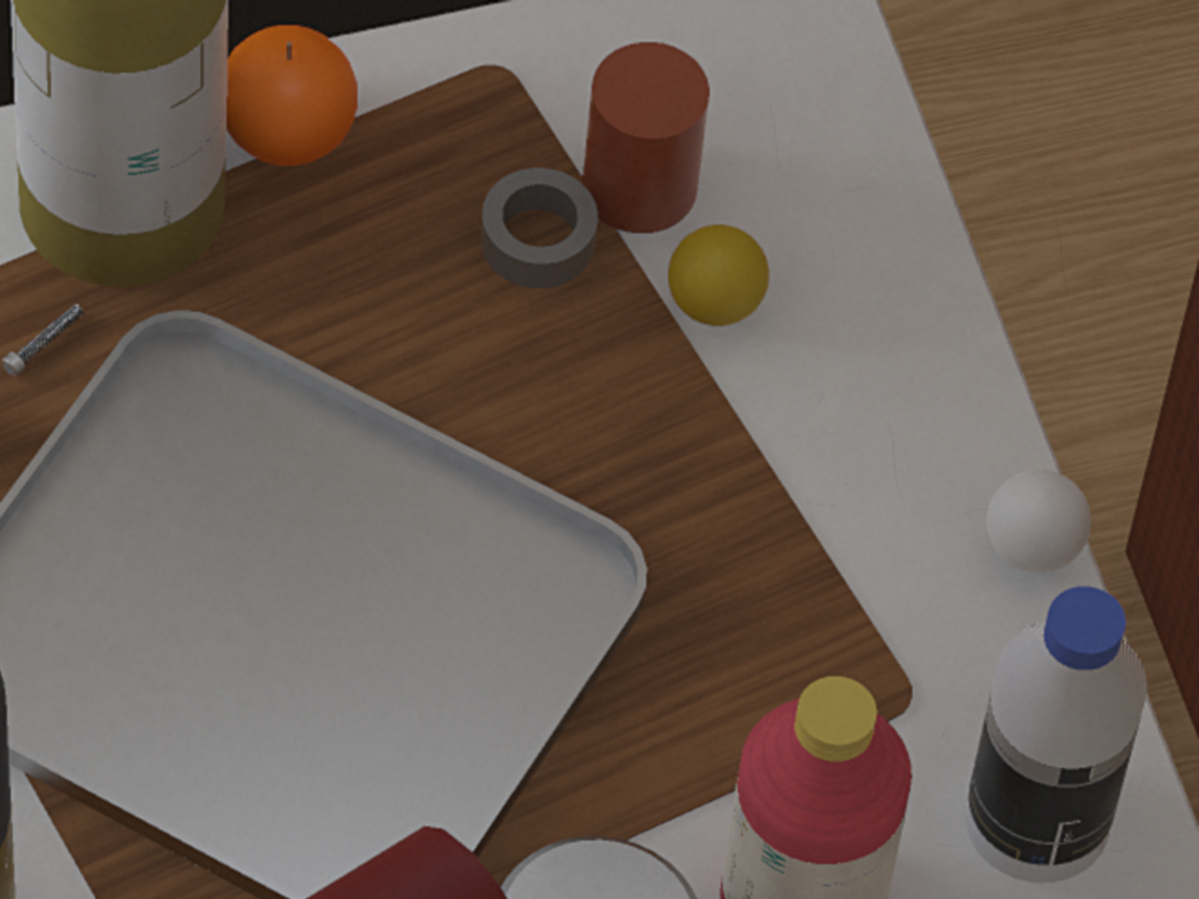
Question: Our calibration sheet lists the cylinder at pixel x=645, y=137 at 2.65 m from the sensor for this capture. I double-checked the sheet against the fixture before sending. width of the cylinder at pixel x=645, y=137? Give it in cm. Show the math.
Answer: Distance = 265.0 cm (as stated)
Opposite edges: (588, 130), (702, 144)
Span in the image = √((702 - 588)² + (144 - 130)²) = 115 px
Focal length ≈ 6340 px
Actual span = distance × span in the image / focal length = 265.0 × 115 / 6340 = 4.8 cm
